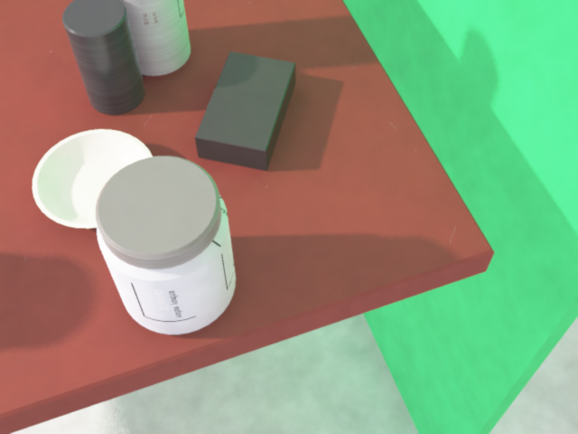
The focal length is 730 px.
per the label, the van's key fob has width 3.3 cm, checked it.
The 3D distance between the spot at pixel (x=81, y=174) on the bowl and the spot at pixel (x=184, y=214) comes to 15.9 cm.
